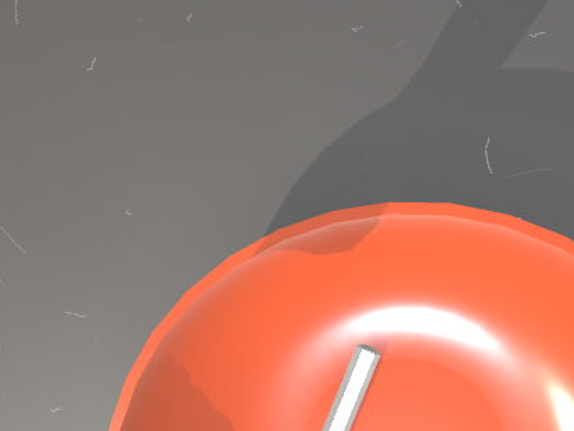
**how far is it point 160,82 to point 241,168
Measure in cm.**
Close to 3.7 centimetres.

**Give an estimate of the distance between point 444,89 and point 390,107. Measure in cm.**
About 1.7 centimetres, straight-line.

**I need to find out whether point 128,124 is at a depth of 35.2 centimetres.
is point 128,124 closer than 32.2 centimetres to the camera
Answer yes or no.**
Yes

